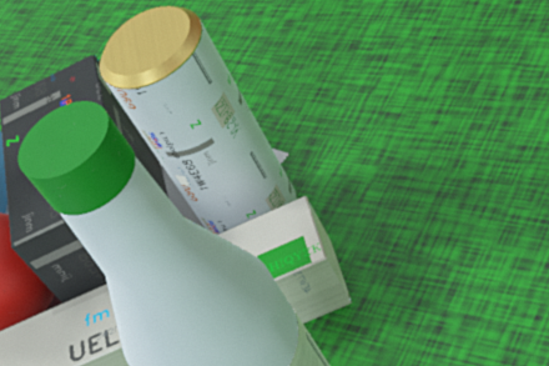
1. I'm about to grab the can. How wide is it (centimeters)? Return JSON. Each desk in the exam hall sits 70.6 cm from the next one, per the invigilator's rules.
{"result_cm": 5.1}
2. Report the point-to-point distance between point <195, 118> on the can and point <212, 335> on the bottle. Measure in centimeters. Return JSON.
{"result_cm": 17.9}
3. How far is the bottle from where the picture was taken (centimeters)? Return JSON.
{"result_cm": 35.3}
